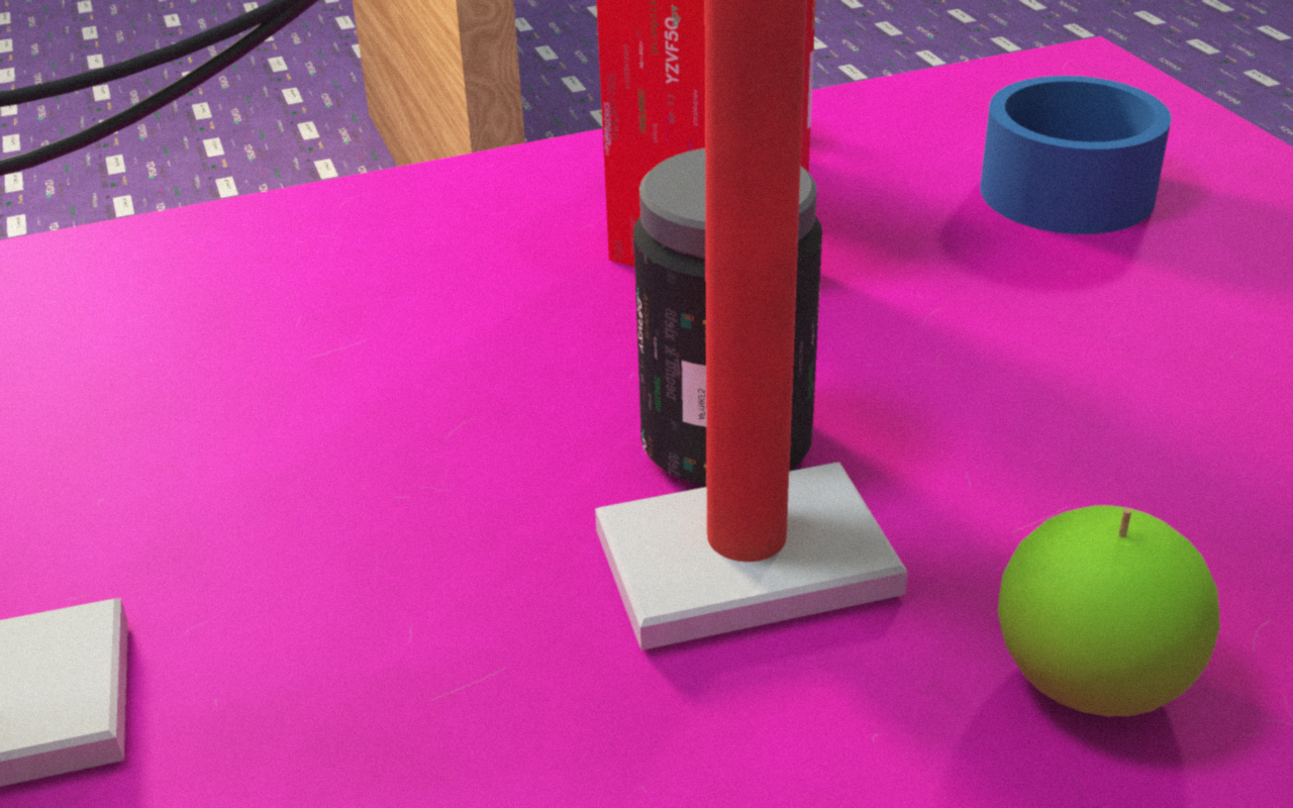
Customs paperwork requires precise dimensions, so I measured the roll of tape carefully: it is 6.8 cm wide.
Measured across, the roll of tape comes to 6.8 cm.
